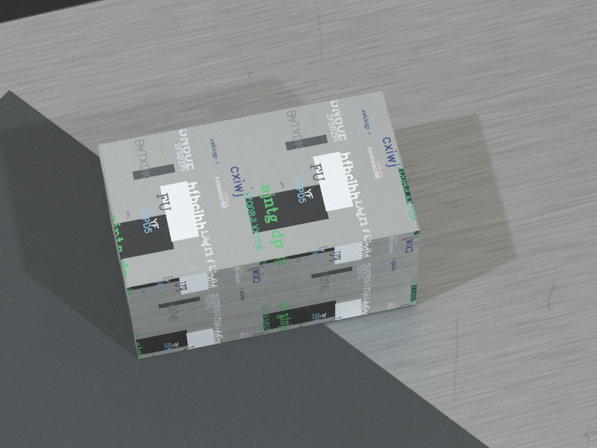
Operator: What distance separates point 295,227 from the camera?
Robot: Maybe 43.6 in.
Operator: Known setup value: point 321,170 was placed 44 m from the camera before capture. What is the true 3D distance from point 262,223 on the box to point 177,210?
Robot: About 1.4 in.
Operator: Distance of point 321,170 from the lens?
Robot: 44 m can't be right. It looks like about 44.1 in.
